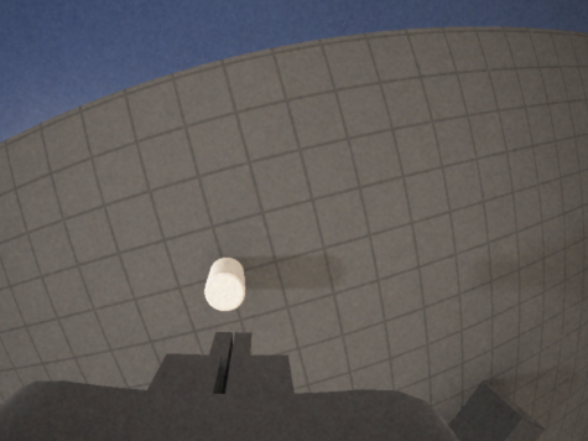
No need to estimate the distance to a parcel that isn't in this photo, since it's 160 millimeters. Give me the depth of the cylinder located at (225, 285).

~180 millimeters.

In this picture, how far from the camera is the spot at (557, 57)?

~238 millimeters.

